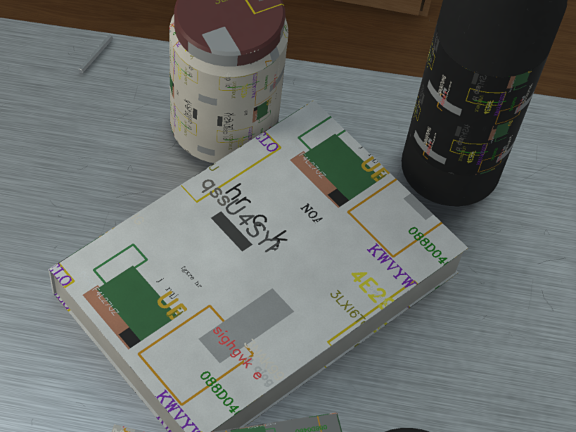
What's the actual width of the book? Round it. About 0.17 m
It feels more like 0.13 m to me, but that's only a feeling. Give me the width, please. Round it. About 0.17 m
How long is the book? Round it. About 0.25 m
